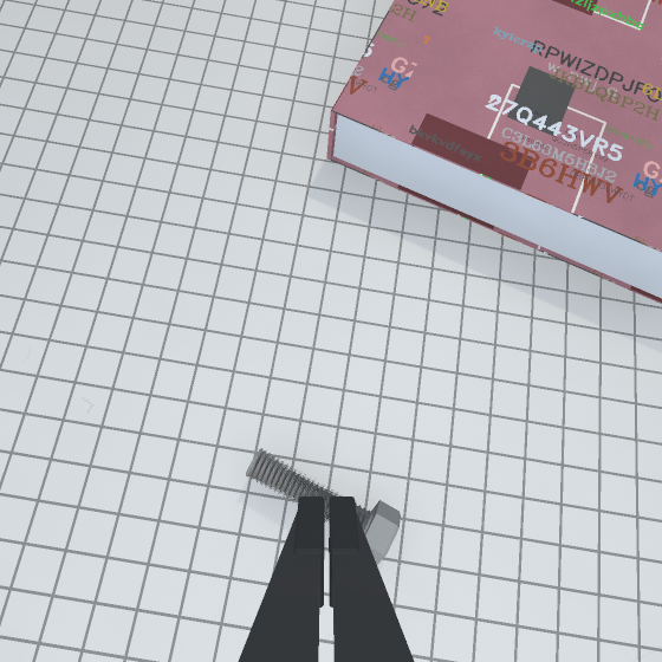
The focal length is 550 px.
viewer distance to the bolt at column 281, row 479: 20.1 cm
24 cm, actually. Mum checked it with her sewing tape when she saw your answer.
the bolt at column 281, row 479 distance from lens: 24 cm
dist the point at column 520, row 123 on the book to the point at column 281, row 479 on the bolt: 20.7 cm
